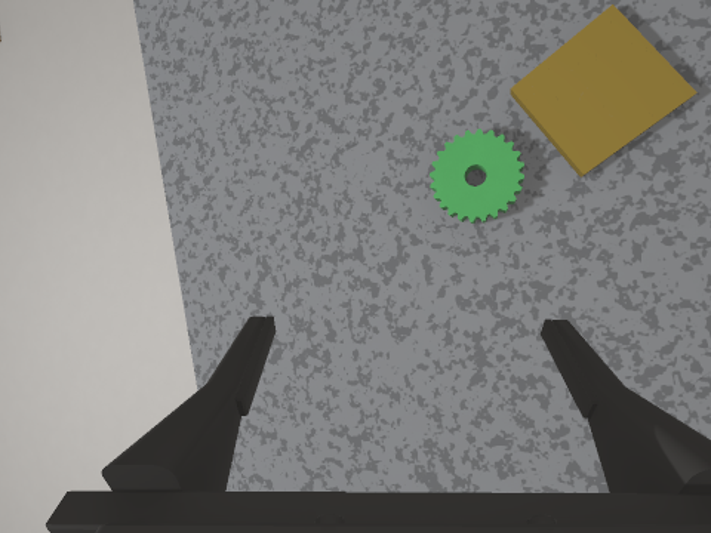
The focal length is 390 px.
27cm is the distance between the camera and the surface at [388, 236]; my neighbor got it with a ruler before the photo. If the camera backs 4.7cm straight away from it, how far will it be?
31.7cm
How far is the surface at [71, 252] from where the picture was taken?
about 168.2cm
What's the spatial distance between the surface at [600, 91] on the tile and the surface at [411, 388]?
about 21.8cm
